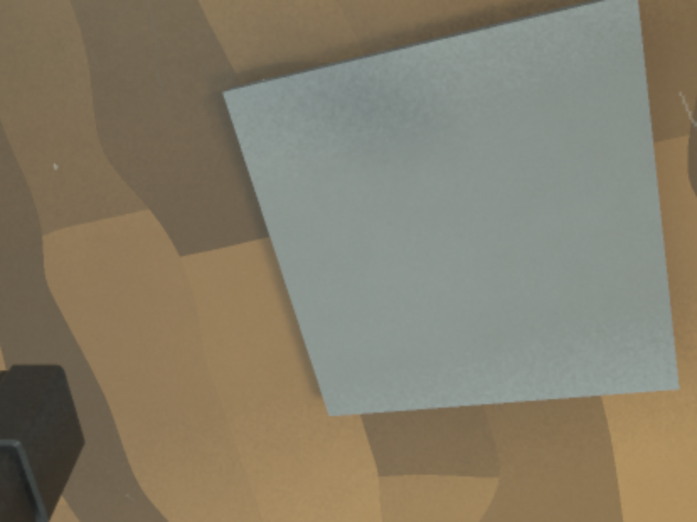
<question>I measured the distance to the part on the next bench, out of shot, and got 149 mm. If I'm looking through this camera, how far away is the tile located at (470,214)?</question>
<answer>196 mm.</answer>
